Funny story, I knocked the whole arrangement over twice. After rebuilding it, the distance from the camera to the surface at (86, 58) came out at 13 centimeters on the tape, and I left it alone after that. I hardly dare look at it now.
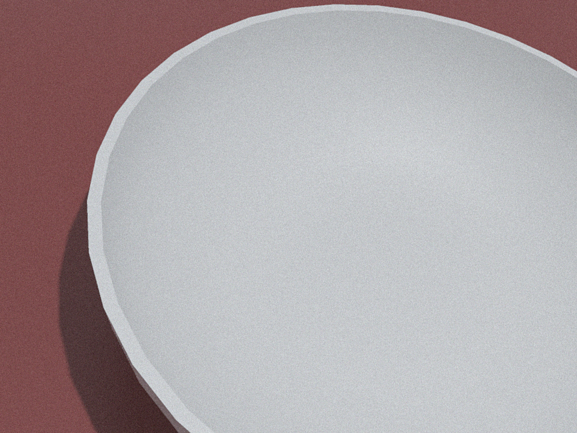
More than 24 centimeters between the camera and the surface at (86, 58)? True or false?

false

